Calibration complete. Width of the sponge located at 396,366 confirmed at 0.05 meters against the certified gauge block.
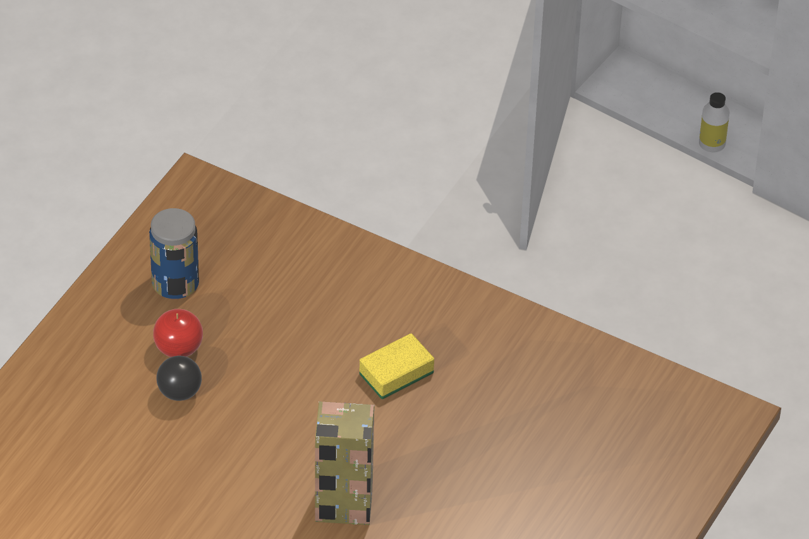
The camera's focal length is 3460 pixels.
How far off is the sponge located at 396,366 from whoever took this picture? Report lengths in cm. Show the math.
True span = 5.0 cm, as given
Opposite edges: (386, 345), (407, 386)
Span in pixels = √((407 − 386)² + (386 − 345)²) = 46 px
Depth = focal length × true span ÷ span in pixels = 3460 × 5.0 ÷ 46 = 376.1 cm
